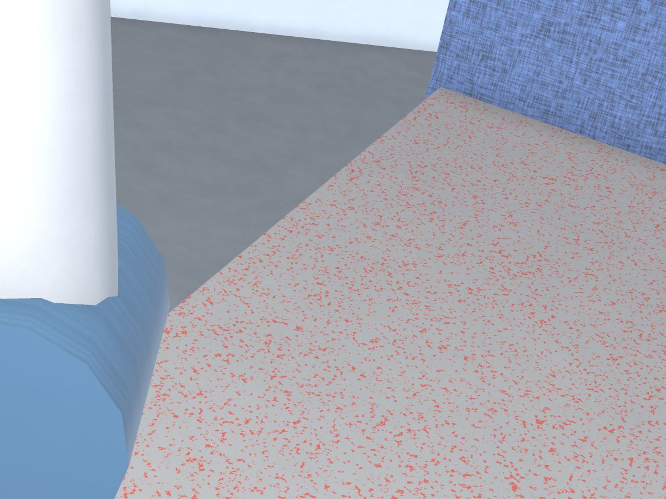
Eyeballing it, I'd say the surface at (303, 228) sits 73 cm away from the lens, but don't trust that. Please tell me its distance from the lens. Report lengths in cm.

103

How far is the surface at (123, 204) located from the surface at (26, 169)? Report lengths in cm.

198

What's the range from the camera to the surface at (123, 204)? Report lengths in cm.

242

